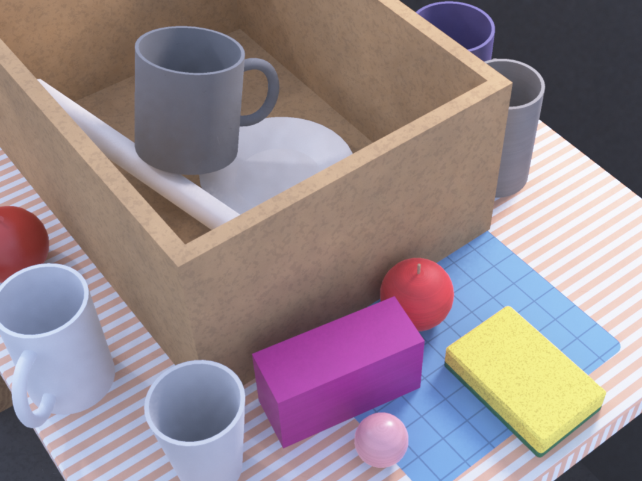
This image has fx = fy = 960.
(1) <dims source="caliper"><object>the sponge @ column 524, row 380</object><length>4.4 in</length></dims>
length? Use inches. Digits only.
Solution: 4.4
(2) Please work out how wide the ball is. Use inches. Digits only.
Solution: 1.5
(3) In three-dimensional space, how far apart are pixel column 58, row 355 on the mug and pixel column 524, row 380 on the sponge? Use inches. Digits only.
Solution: 13.7
